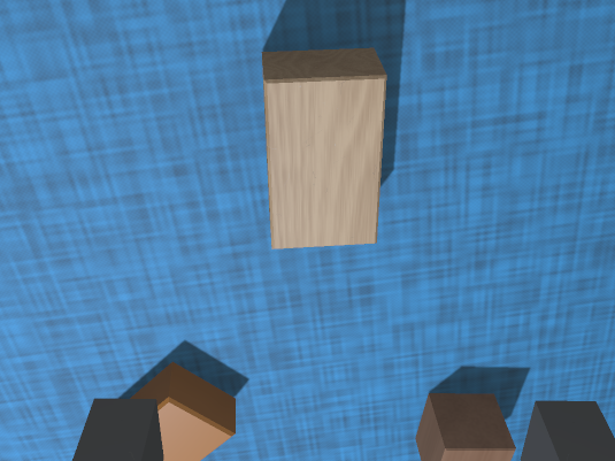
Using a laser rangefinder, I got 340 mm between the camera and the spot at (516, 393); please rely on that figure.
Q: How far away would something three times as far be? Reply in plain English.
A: That comes to 1020 mm.
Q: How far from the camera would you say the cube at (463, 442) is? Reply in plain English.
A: 311 mm.
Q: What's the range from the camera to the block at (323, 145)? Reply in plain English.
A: 222 mm from the camera.
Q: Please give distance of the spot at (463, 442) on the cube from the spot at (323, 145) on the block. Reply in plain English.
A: It comes to 166 mm.
